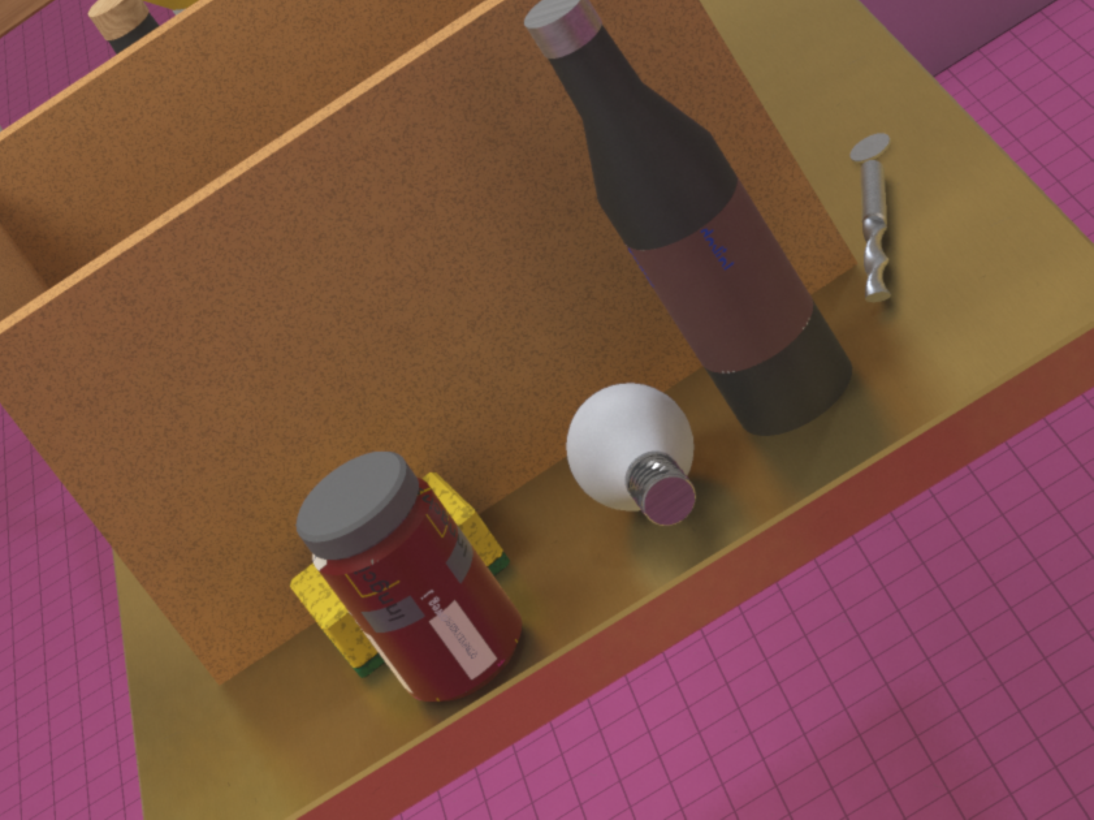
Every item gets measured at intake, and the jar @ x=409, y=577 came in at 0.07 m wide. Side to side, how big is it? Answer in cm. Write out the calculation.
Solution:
Actual span ~ 7.0 cm (as stated)
There's nothing to calculate: the width is 7.0 cm.
